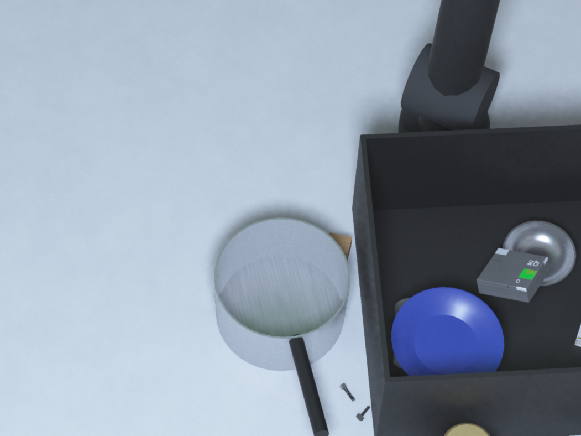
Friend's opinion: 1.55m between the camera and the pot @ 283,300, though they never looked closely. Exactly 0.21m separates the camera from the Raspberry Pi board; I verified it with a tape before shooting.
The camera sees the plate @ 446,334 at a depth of 3.49m.
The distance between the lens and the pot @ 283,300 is 3.59m.
